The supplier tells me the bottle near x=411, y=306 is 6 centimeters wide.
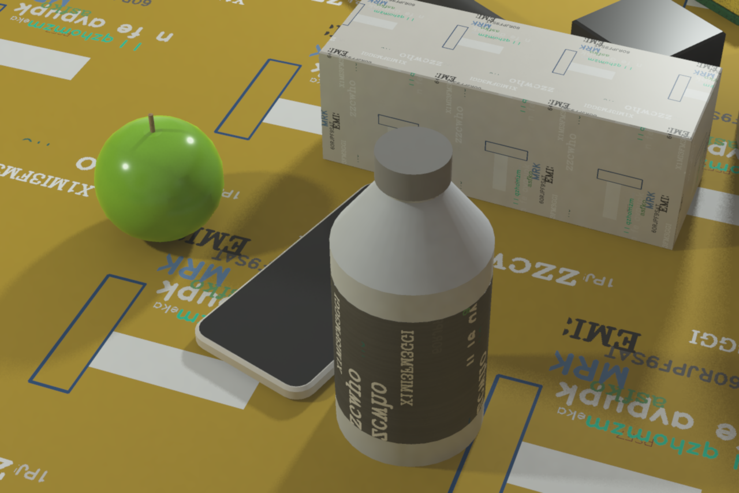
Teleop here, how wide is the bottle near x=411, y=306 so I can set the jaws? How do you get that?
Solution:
Physical span = 6.0 cm (given)
No estimate is needed, so the answer is 6.0 cm.
